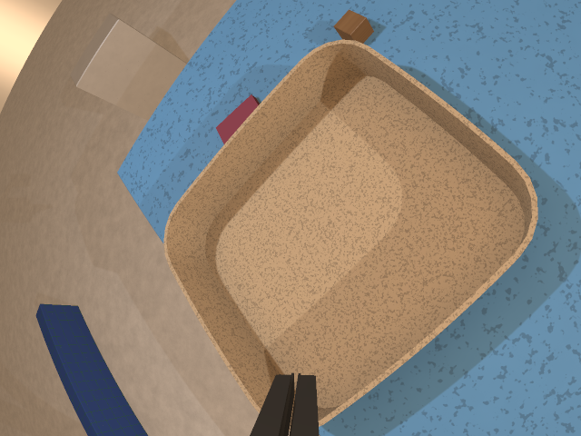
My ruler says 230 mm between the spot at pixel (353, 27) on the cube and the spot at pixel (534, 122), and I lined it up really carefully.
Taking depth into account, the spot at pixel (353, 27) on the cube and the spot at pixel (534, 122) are 230 mm apart.
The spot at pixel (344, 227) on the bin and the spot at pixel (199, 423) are 1362 mm apart.
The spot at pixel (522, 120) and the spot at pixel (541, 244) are 126 mm apart.
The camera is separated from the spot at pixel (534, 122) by 315 mm.
